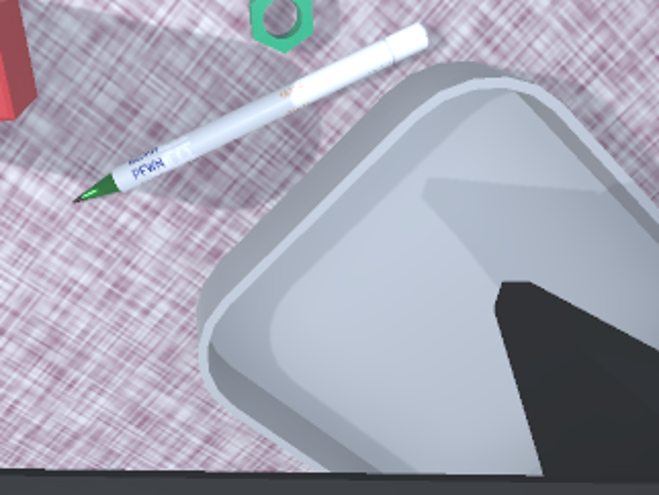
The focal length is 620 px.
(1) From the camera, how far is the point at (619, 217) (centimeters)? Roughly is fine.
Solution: Somewhere near 26 centimeters.
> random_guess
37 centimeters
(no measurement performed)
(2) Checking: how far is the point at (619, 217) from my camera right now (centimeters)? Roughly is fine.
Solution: Roughly 26 centimeters.
